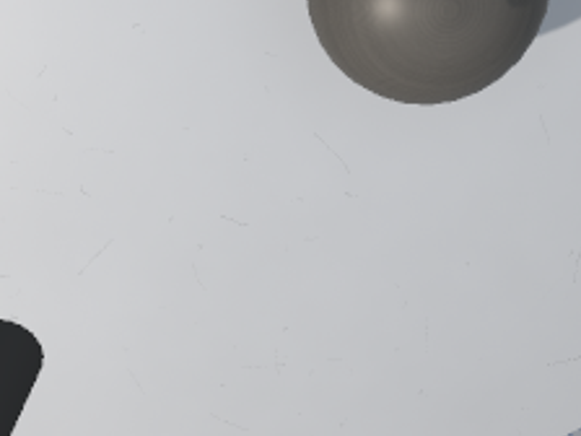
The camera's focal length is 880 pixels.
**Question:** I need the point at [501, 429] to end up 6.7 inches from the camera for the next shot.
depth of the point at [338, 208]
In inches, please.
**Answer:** 12.1

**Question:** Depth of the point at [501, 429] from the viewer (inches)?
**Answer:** 14

